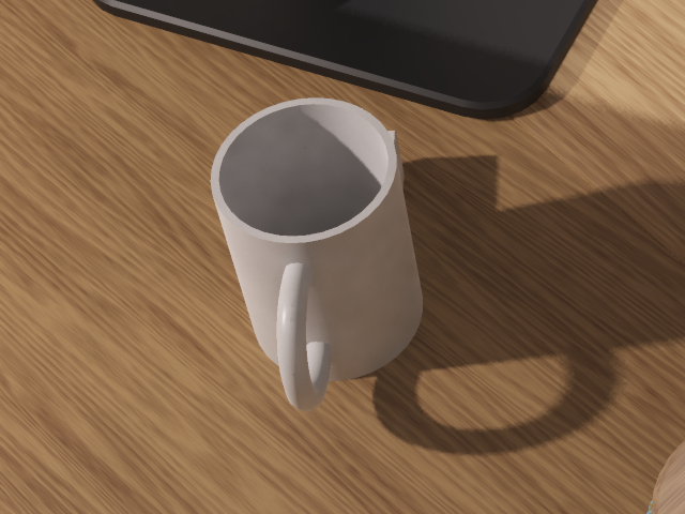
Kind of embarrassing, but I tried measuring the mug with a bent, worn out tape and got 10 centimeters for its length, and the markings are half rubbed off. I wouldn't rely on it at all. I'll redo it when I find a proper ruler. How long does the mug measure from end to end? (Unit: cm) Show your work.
Distance from the camera ≈ 71.6 cm
Endpoints: (282, 102), (365, 374)
Apparent size = sqrt((365 - 282)^2 + (374 - 102)^2) = 284 px
Focal length ≈ 1970 px
Real size = distance from the camera * apparent size / focal length = 71.6 * 284 / 1970 = 10.3 cm
